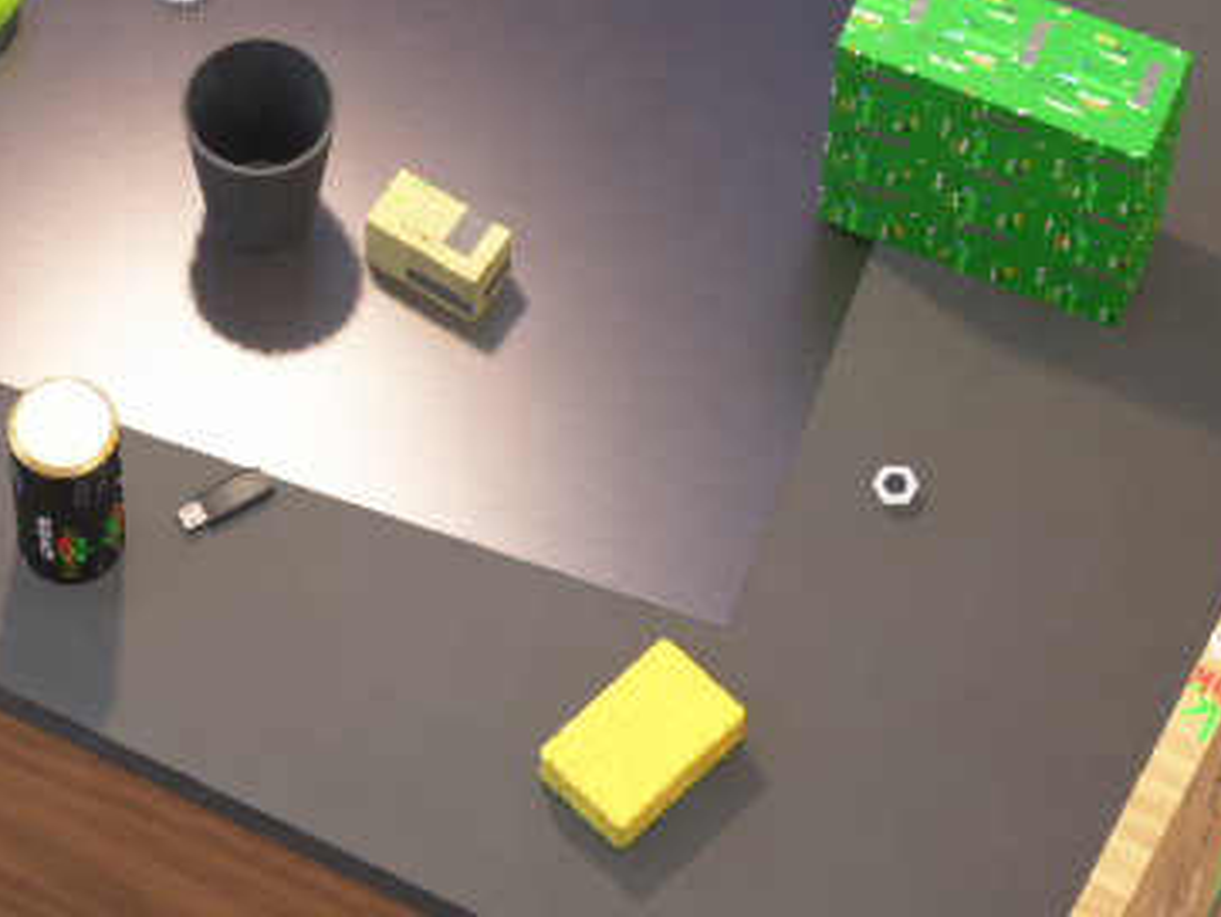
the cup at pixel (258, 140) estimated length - 0.4 ft
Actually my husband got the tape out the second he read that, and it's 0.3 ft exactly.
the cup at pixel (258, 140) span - 0.3 ft
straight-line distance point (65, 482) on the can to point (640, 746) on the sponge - 0.8 ft
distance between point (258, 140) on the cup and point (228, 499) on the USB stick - 0.5 ft
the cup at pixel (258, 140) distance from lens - 10.3 ft
